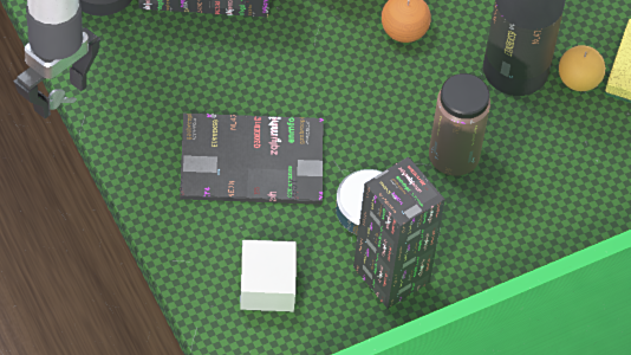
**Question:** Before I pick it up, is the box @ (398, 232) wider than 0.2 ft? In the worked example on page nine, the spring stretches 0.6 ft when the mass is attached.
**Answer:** yes

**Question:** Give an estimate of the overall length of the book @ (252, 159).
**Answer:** Probably 0.6 ft.

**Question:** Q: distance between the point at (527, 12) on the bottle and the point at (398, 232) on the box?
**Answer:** roughly 1.2 ft

